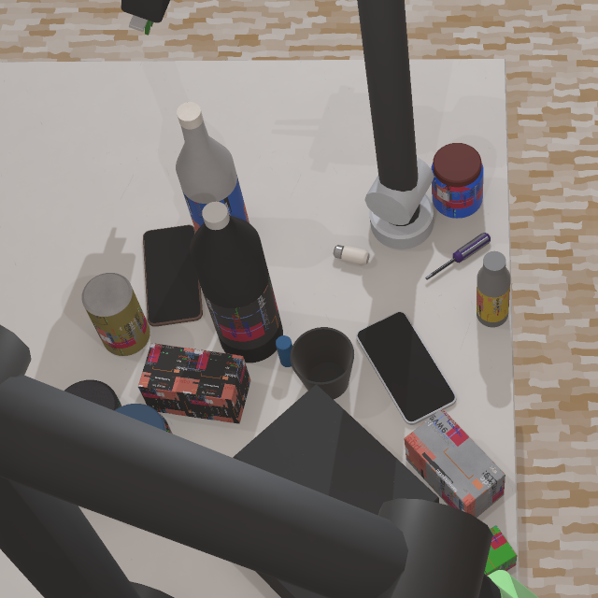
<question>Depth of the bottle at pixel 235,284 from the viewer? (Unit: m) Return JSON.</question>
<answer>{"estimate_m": 1.64}</answer>
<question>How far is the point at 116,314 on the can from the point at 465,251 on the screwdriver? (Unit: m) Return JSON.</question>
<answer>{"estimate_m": 0.49}</answer>
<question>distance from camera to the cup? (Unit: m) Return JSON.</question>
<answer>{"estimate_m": 1.81}</answer>
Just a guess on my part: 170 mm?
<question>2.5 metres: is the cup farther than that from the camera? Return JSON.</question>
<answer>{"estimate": false}</answer>
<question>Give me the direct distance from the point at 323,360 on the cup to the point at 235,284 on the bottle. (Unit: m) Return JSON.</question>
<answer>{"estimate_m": 0.22}</answer>
